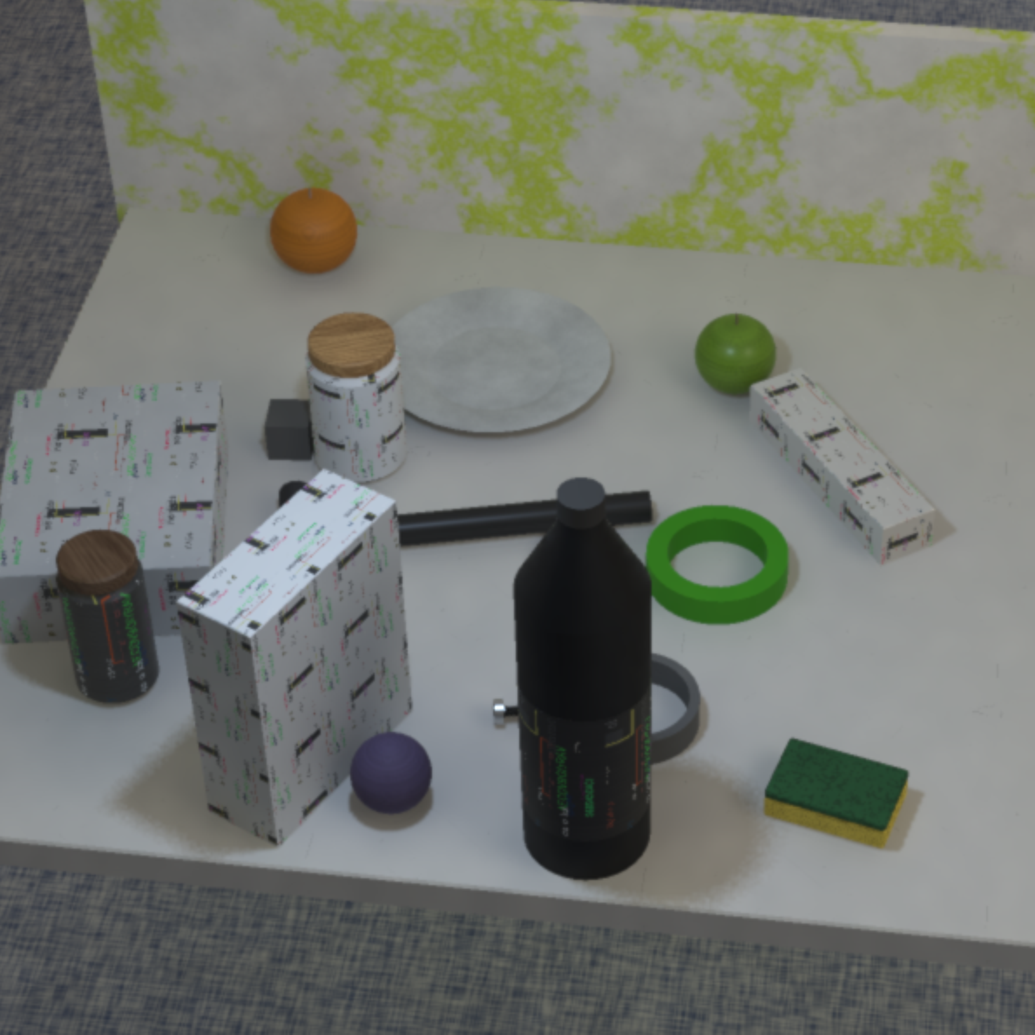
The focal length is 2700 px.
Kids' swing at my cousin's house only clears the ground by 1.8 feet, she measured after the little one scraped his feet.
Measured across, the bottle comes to 0.3 feet.
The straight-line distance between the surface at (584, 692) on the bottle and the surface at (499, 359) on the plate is 1.9 feet.
